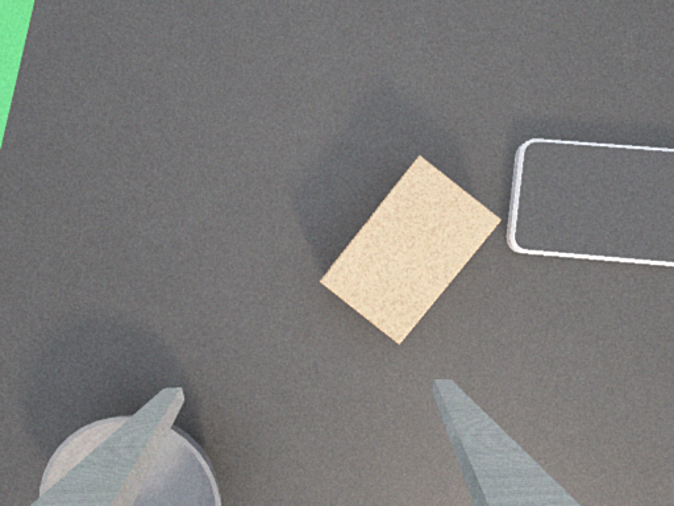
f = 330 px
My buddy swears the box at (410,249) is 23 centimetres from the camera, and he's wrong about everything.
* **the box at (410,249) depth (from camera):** 19 centimetres
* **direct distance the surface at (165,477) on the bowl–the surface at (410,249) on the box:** 23 centimetres
